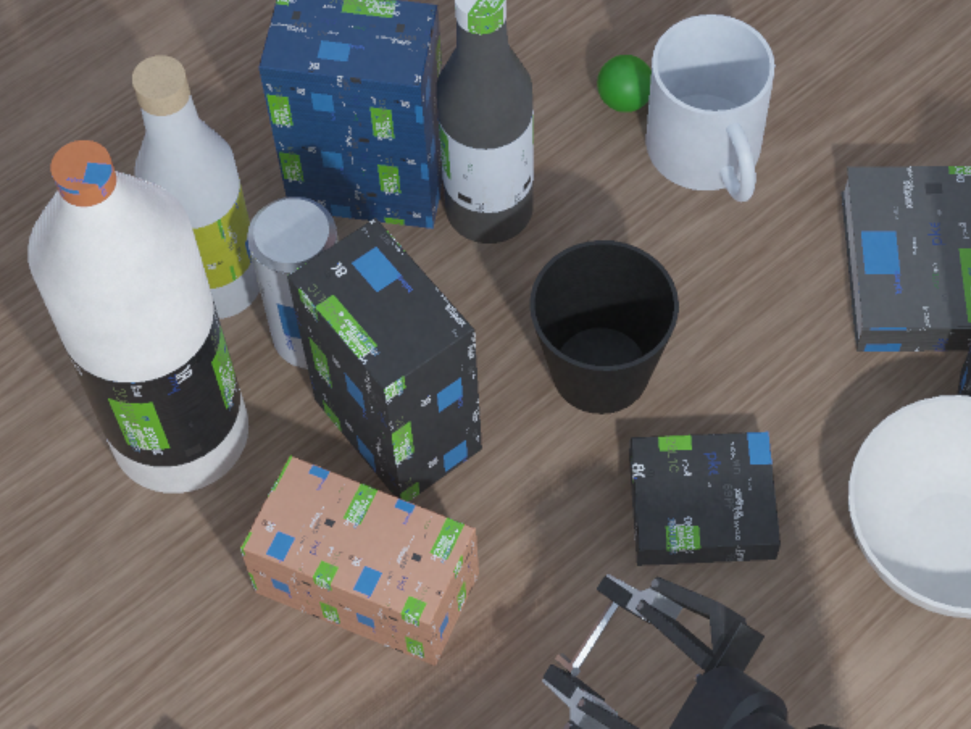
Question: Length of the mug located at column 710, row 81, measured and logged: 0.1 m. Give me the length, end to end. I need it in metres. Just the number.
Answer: 0.1

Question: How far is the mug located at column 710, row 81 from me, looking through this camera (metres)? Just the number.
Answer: 1.18

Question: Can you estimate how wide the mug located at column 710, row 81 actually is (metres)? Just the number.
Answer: 0.07

